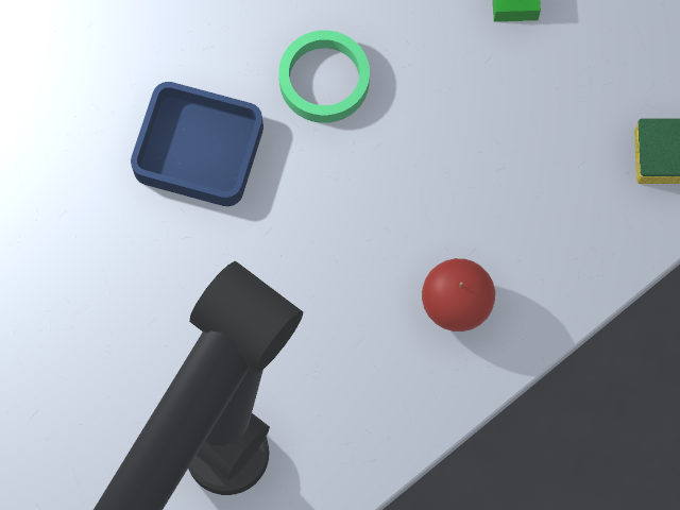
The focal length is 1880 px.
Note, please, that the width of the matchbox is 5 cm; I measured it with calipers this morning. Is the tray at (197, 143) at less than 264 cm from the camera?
Yes
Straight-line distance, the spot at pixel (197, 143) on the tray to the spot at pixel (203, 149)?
Roughly 1 cm
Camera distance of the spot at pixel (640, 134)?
Roughly 199 cm
